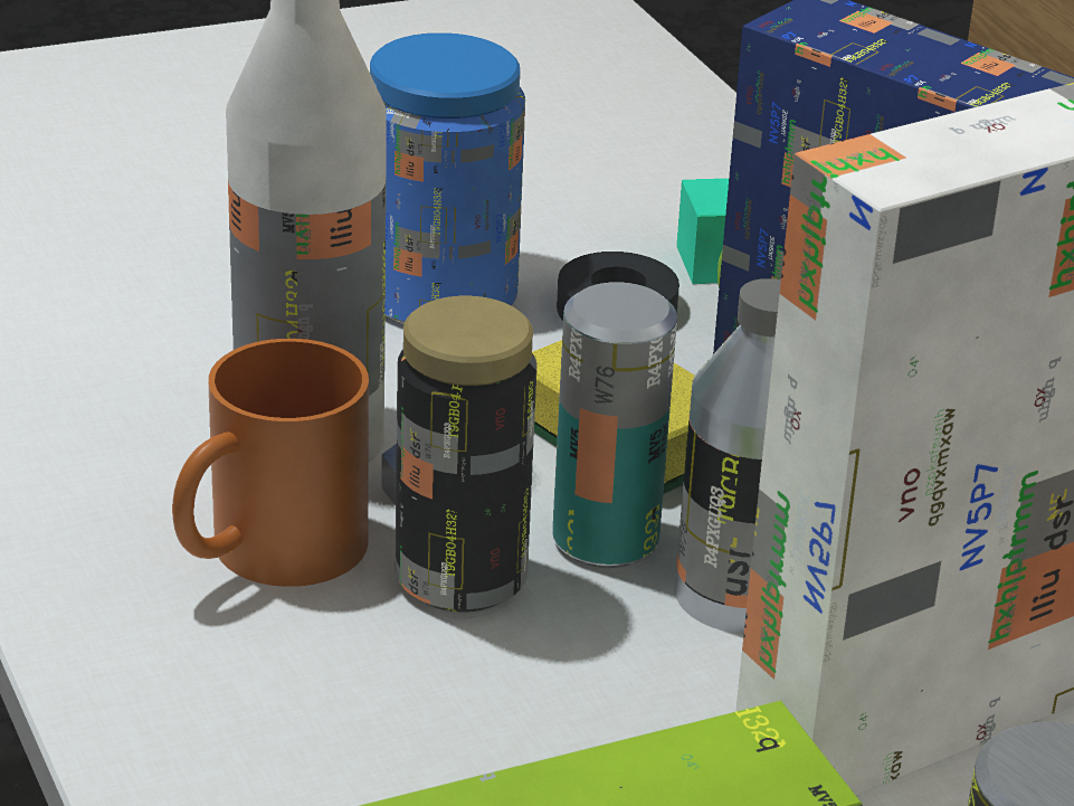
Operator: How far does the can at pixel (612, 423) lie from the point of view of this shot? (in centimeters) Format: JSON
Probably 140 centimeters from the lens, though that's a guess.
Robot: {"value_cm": 119.8}
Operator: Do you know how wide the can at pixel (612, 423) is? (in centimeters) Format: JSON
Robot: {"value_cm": 5.2}
